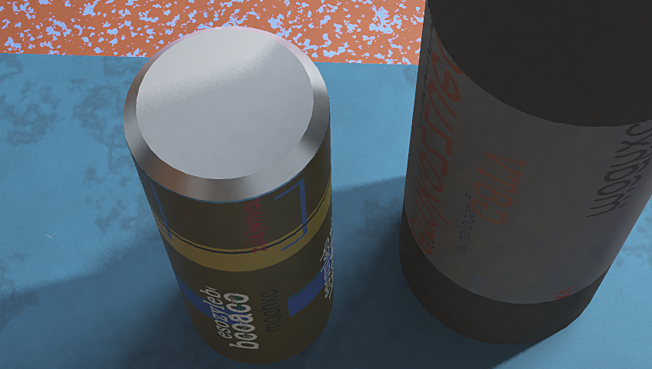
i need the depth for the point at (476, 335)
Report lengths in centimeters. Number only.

36.7

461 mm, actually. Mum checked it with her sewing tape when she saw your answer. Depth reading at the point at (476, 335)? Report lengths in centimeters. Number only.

46.1

